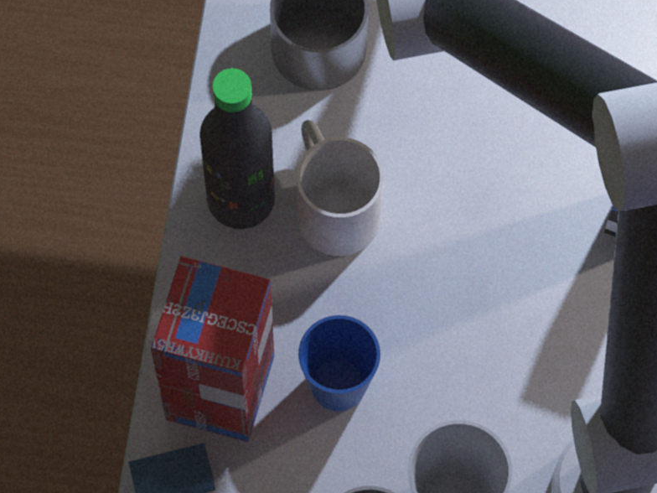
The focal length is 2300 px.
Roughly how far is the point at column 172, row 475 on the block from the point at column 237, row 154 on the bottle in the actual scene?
approximately 0.9 feet
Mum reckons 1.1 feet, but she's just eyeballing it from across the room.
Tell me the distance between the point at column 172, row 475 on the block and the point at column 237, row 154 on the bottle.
approximately 0.9 feet
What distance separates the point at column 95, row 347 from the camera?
approximately 9.6 feet
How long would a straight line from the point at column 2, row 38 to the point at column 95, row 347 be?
approximately 1.5 feet
